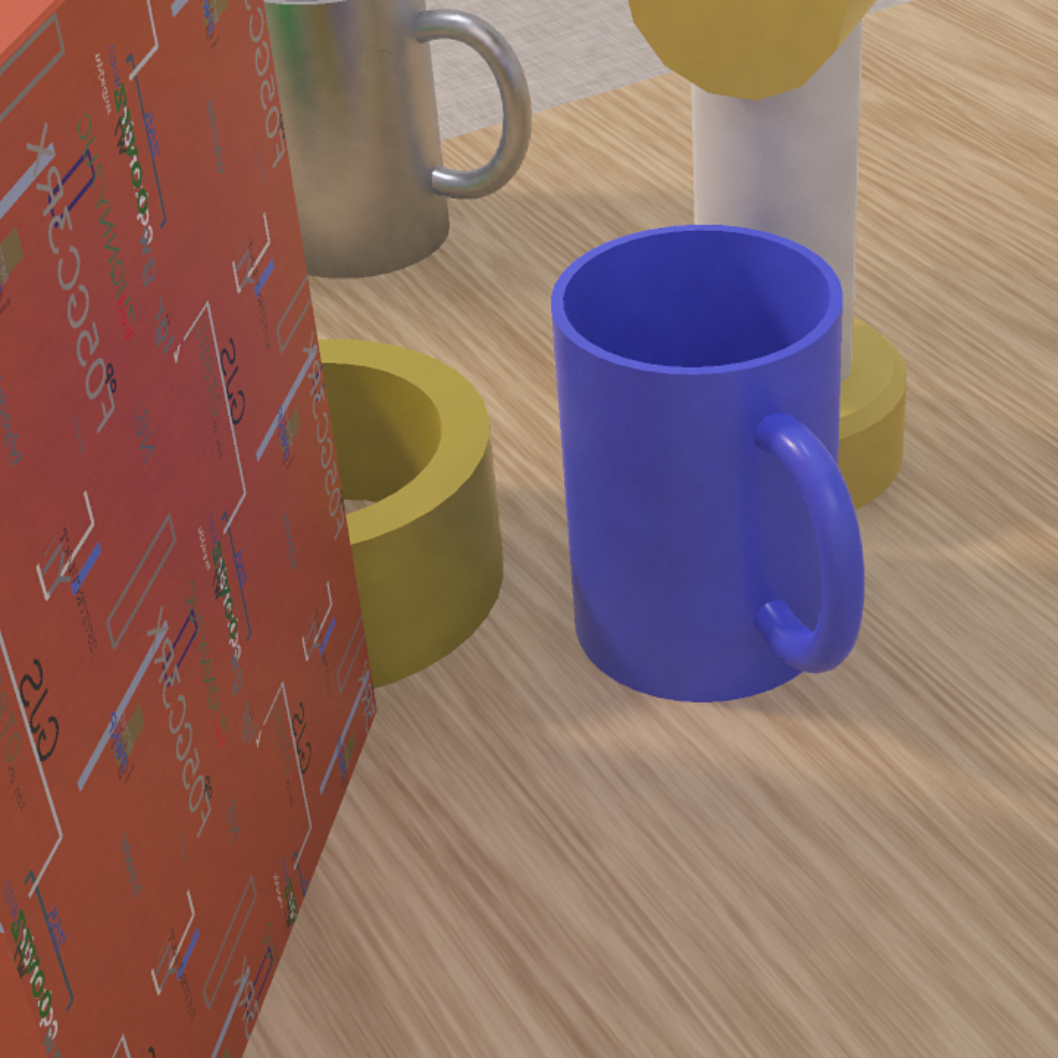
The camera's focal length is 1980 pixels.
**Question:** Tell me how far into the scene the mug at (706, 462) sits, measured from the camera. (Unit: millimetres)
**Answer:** About 465 millimeters.

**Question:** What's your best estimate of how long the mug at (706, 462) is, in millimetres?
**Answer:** About 122 millimeters.

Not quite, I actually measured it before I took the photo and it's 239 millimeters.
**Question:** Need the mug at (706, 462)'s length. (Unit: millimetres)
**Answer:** 239 millimeters.

